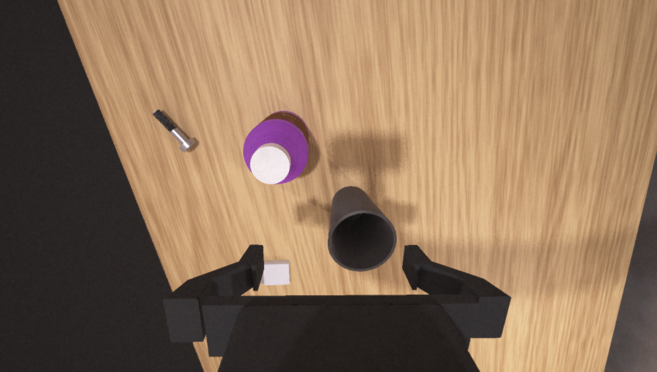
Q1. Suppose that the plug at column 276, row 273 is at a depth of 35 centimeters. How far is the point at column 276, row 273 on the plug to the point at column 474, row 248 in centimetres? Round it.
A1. 24 centimeters

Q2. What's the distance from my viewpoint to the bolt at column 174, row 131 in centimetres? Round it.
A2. 29 centimeters

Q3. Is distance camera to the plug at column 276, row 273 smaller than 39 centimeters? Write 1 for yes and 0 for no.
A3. 1

